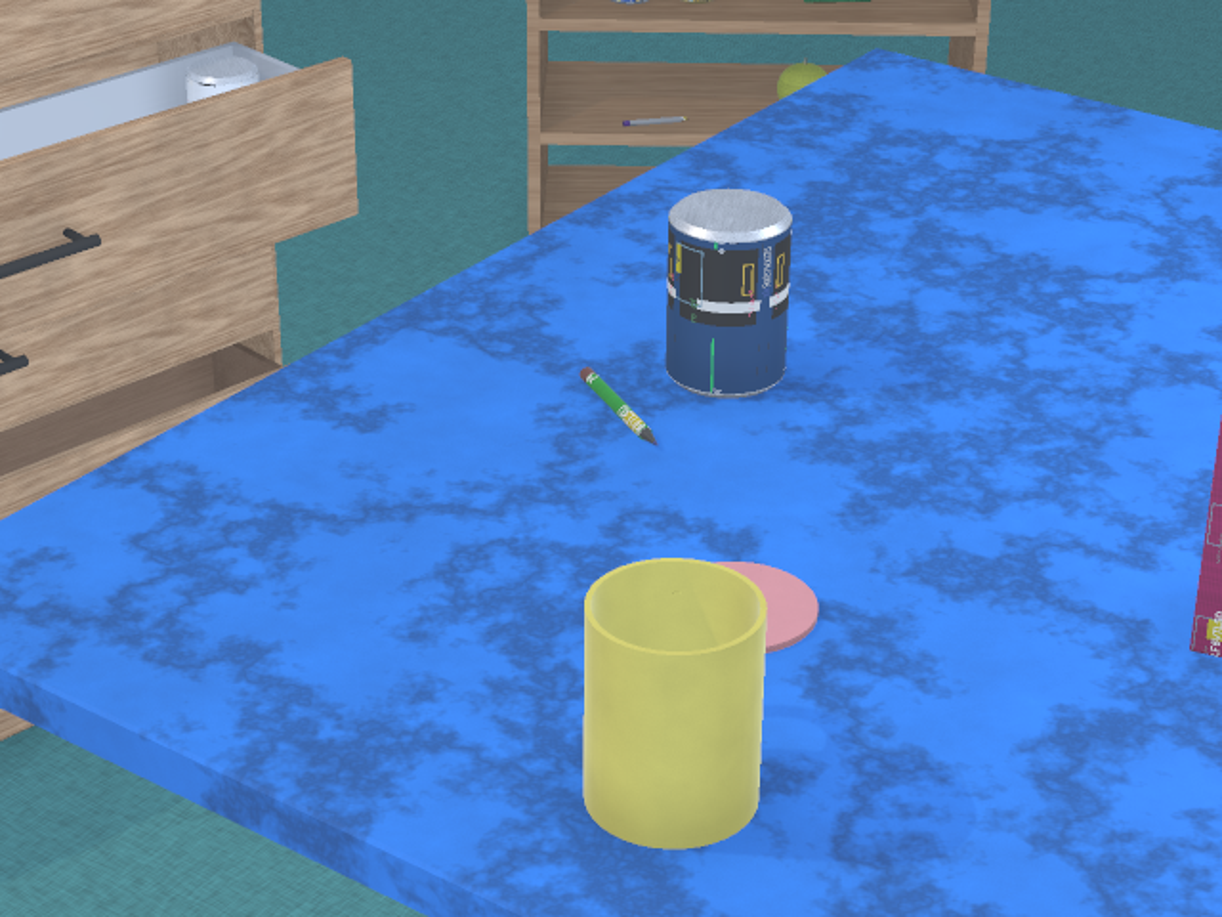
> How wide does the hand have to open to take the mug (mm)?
Just about 81 mm.
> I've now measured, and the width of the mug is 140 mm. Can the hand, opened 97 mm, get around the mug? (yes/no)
No.
